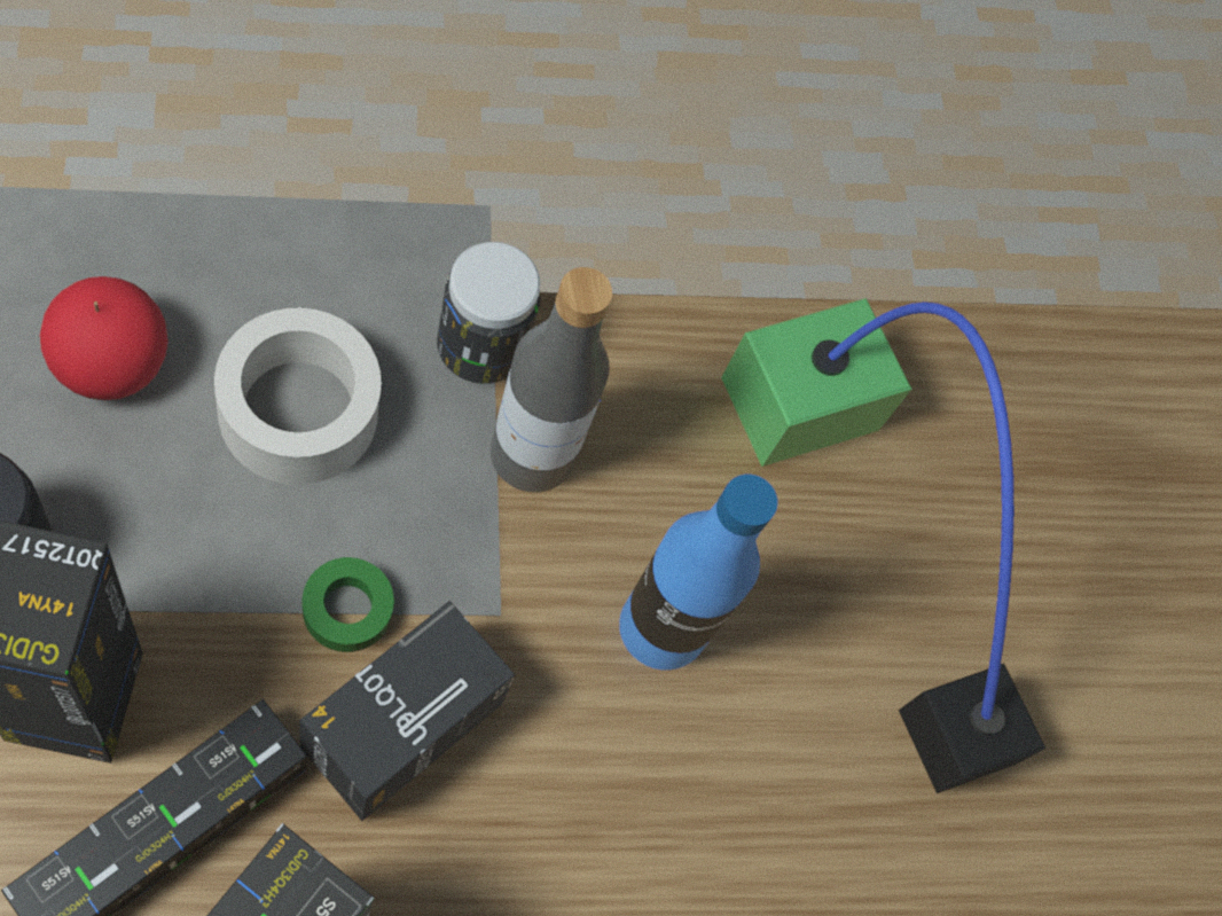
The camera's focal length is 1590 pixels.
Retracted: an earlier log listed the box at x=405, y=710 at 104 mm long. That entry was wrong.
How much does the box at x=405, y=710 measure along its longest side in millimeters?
About 127 mm
